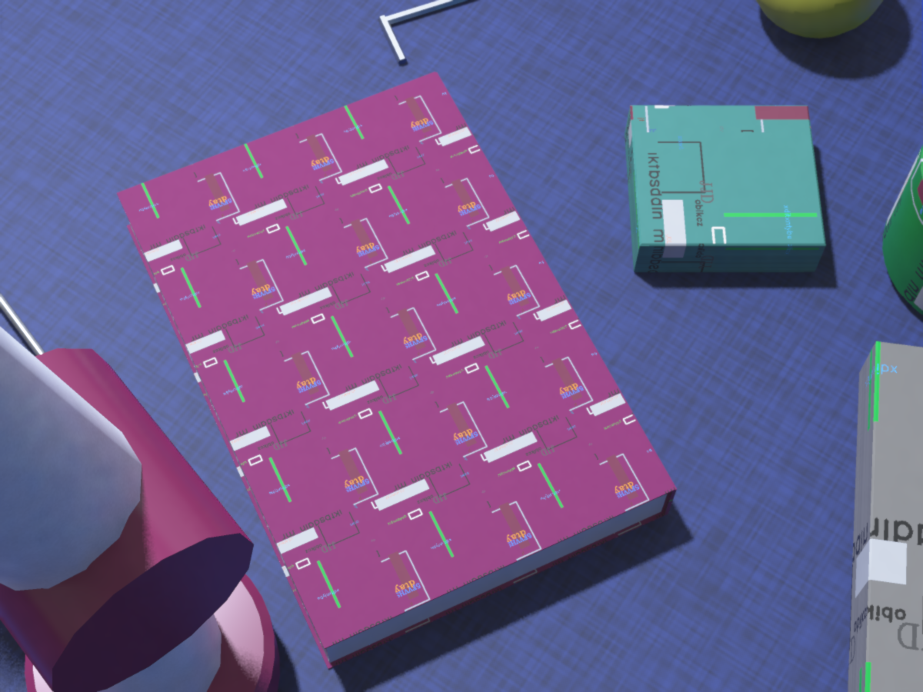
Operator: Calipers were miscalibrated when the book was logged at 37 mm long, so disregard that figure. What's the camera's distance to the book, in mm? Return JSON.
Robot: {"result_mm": 726}
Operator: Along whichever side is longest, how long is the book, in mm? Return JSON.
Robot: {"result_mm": 236}
